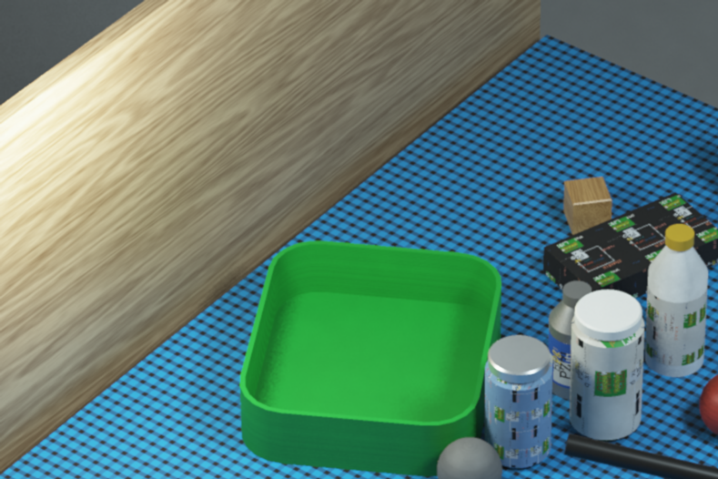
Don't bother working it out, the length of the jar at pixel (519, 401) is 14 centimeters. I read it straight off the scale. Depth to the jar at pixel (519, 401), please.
It's 479 centimeters away.

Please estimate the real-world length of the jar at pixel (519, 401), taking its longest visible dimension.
It's 14 centimeters long.

